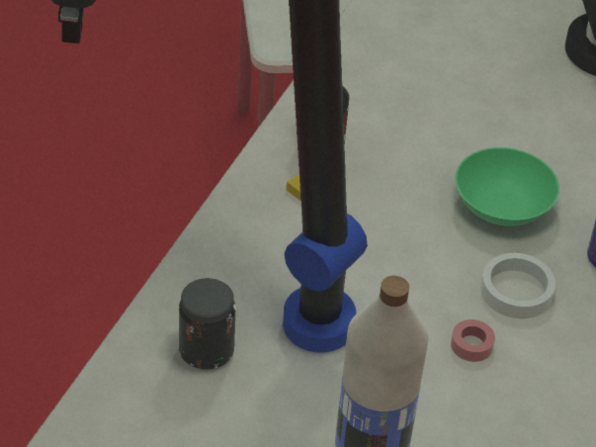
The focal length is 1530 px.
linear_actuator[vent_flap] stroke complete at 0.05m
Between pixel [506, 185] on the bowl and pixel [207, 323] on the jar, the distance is 0.54m.
